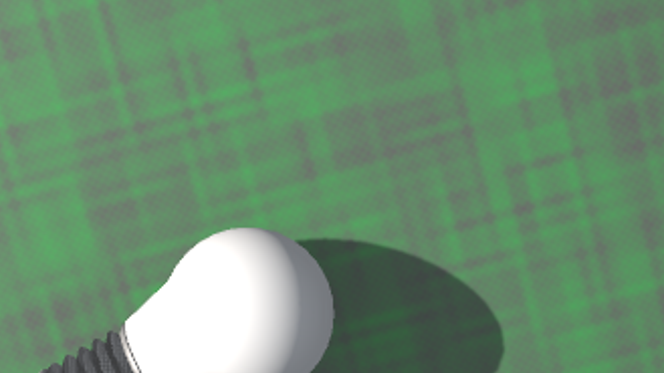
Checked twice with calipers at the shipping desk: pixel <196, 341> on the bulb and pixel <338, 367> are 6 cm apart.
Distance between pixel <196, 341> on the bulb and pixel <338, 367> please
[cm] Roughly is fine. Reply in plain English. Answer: 6 cm
